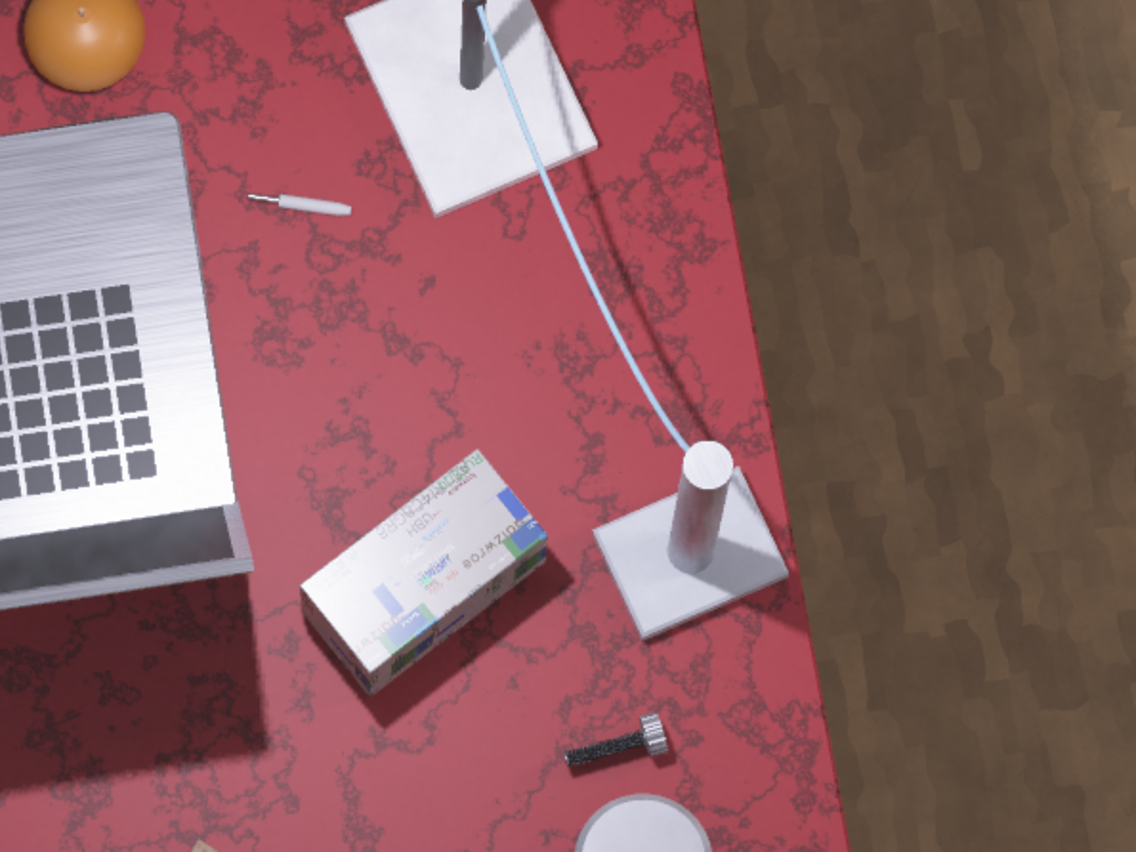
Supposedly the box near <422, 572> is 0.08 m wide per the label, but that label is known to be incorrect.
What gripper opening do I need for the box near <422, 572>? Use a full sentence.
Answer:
The box near <422, 572> has a width of 0.07 m.
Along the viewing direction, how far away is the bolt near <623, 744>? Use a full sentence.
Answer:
The range from the camera to the bolt near <623, 744> is 3.92 m.
